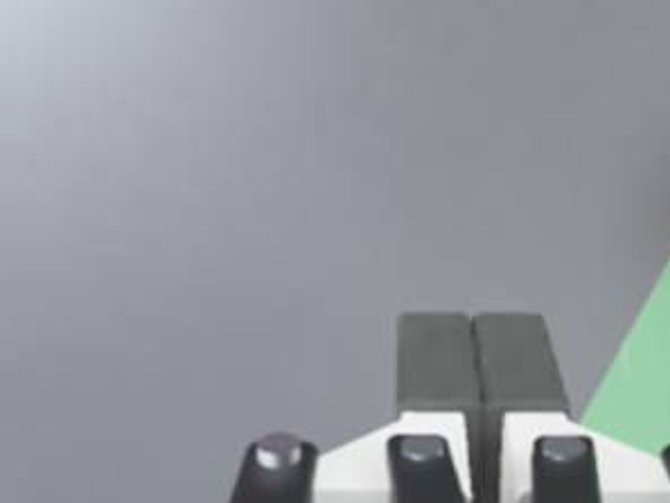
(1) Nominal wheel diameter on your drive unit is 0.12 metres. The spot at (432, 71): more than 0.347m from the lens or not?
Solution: no
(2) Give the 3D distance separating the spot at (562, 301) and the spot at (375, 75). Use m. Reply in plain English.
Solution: From the spot at (562, 301) to the spot at (375, 75) it is 0.067m.
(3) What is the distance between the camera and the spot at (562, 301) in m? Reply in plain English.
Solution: The camera is separated from the spot at (562, 301) by 0.246m.
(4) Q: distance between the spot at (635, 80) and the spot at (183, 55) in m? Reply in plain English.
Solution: The Euclidean distance from the spot at (635, 80) to the spot at (183, 55) measures 0.096m.
